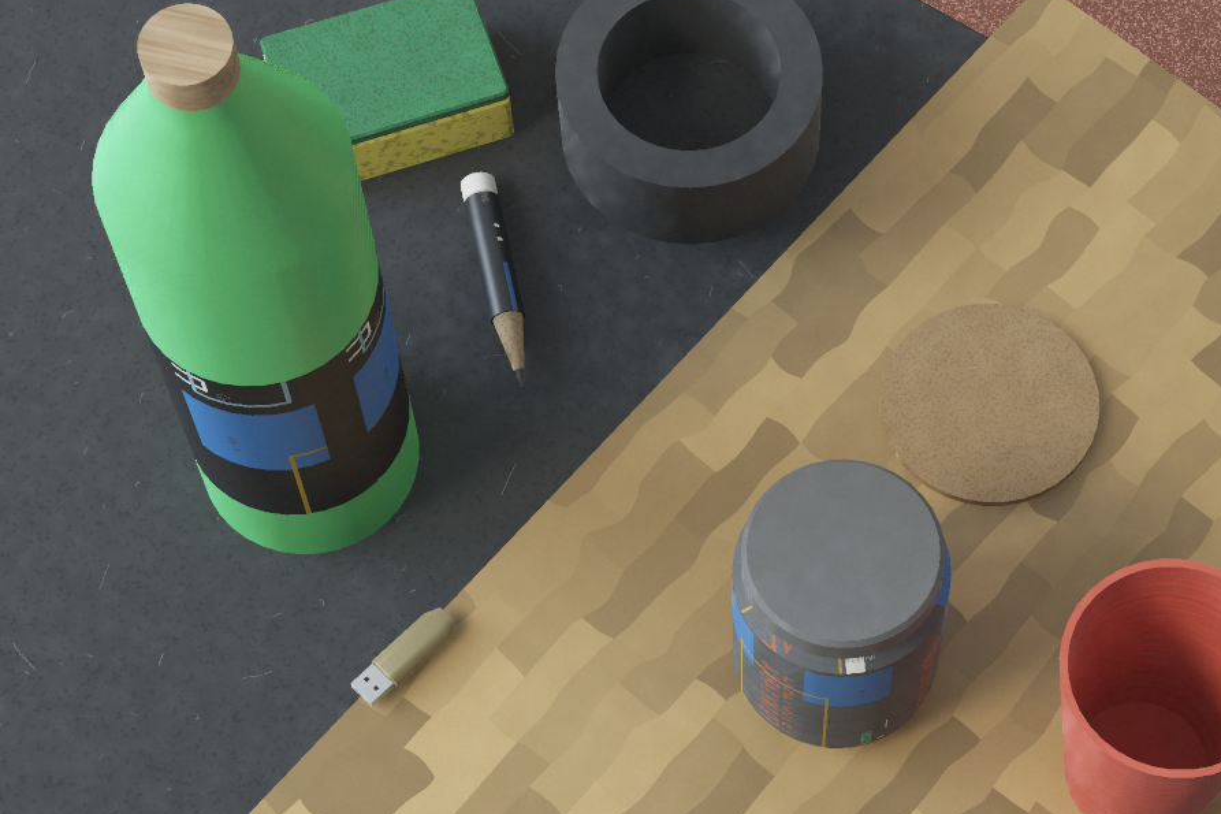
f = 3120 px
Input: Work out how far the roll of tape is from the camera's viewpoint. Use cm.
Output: 132.4 cm
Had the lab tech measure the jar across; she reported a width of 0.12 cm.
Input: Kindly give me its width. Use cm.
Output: It looks closer to 7.9 cm, so I'd double-check that 0.12 cm.
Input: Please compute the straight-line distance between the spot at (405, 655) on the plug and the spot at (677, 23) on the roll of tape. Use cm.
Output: 30 cm
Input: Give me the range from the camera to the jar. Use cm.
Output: 113.2 cm
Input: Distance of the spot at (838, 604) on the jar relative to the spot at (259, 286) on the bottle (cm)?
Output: 23.9 cm
